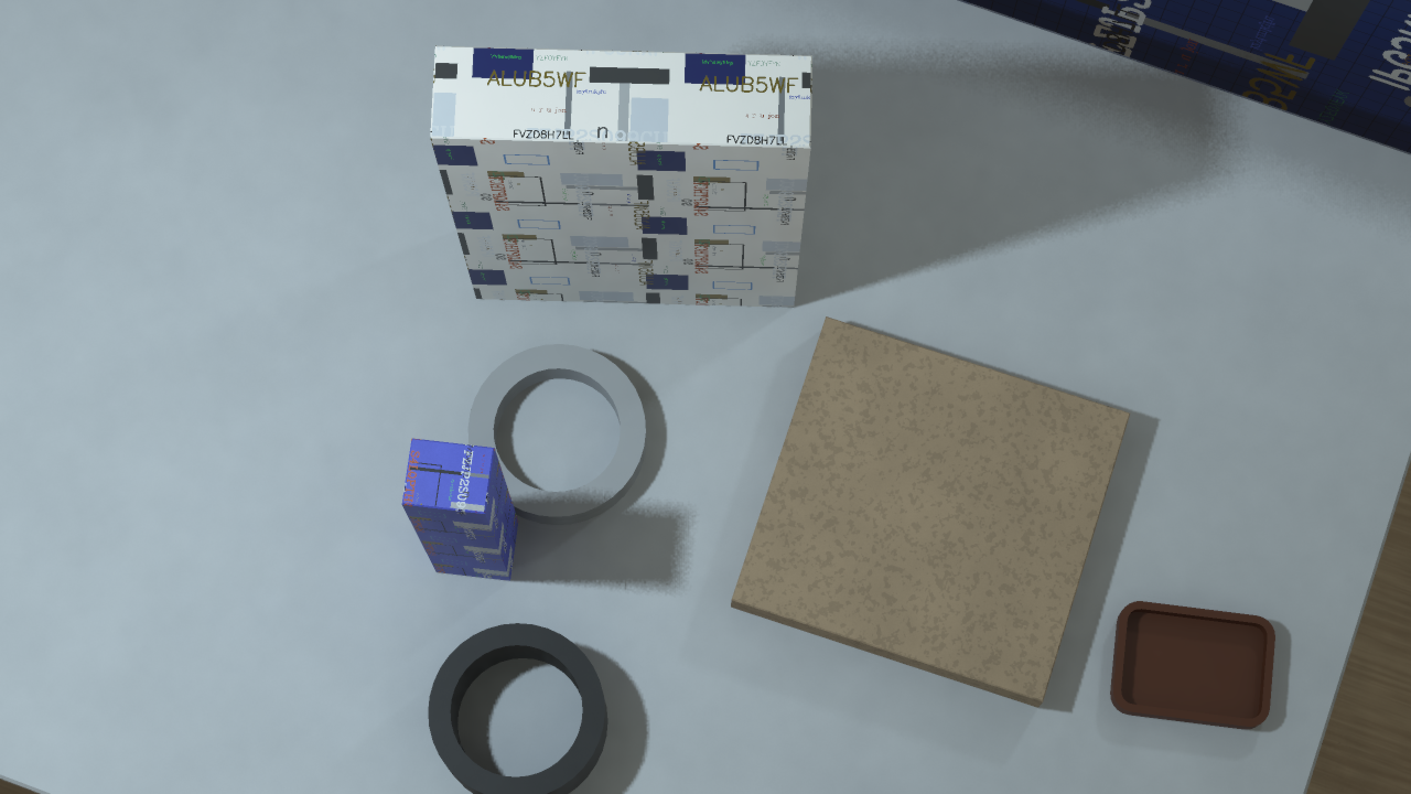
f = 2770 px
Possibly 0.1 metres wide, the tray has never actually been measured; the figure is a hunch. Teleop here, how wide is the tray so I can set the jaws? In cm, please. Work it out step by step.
Distance ≈ 163.8 cm
Opposite edges: (1113, 655), (1271, 675)
Size in the image = √((1271 - 1113)² + (675 - 655)²) = 159 px
True size = distance · size in the image / focal length = 163.8 · 159 / 2770 = 9.4 cm
